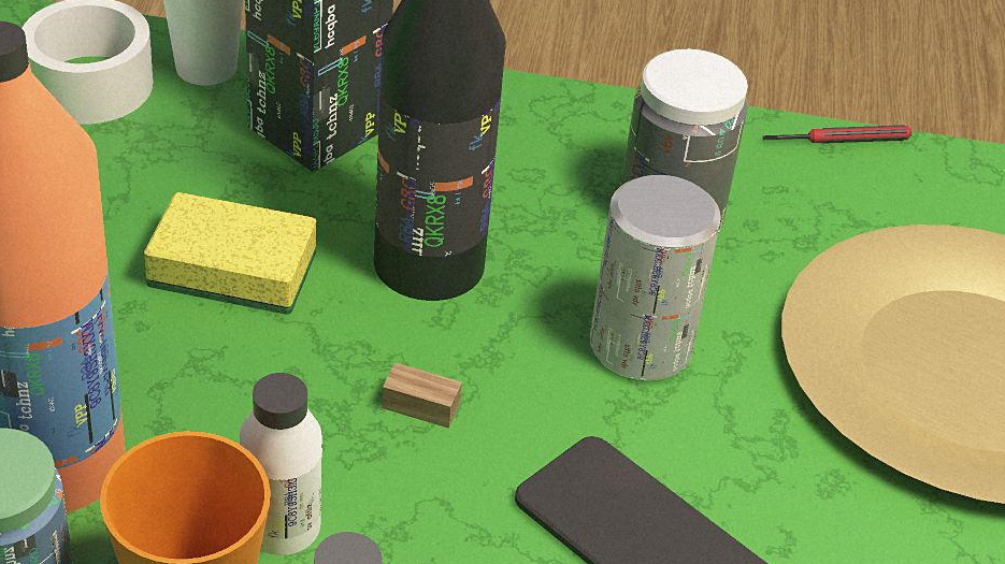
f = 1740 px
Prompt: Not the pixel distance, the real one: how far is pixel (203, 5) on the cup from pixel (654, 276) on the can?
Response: 41.8 cm

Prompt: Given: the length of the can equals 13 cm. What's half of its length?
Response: 6.5 cm

